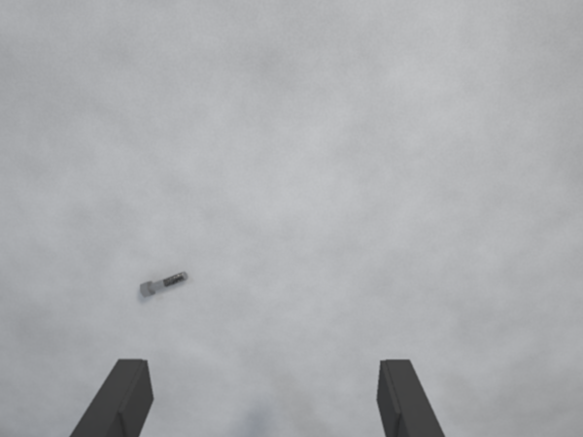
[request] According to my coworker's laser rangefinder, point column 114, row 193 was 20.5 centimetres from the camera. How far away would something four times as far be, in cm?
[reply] That would be 82 centimetres.
